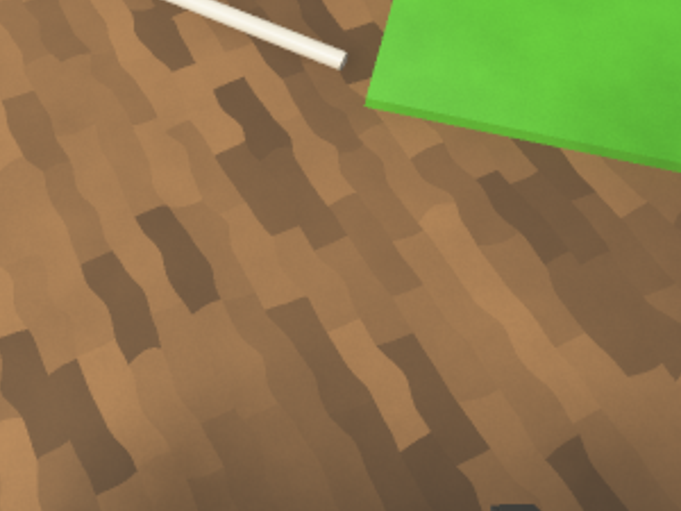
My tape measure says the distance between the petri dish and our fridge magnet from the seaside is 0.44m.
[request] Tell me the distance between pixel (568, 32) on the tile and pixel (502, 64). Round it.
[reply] about 0.03m
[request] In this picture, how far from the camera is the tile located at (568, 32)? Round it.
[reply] about 0.28m
